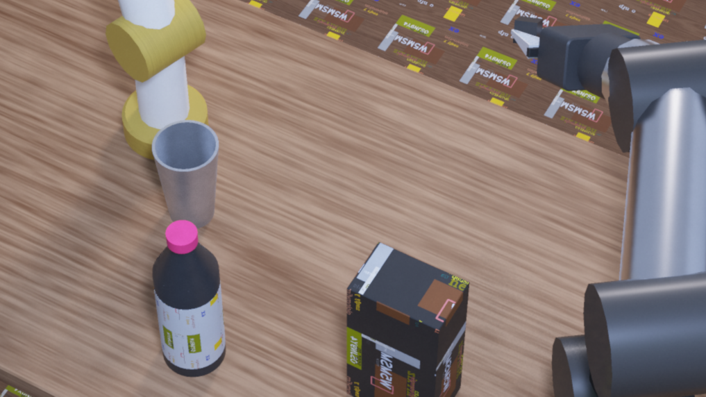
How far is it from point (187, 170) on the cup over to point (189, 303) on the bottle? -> 0.18 m
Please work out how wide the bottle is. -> 0.06 m
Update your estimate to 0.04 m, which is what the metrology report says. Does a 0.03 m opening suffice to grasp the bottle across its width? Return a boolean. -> False
